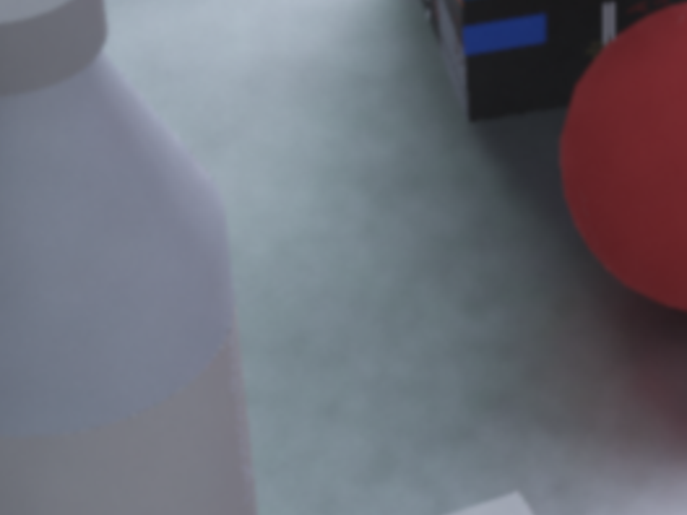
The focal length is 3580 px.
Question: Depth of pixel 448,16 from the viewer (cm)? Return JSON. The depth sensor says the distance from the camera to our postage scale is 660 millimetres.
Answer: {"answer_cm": 77.5}

